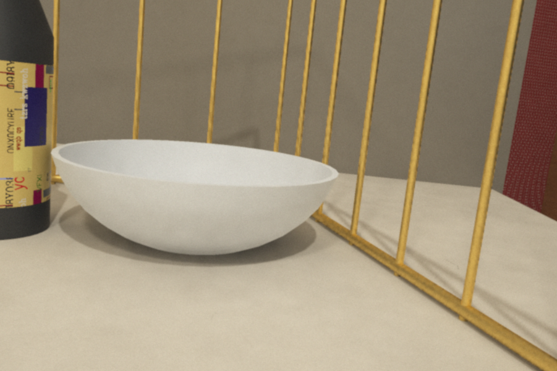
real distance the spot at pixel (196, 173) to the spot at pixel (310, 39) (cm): 11.8
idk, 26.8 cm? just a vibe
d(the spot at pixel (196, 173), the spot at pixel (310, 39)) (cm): 11.8
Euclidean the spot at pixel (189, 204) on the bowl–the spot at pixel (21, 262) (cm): 7.5
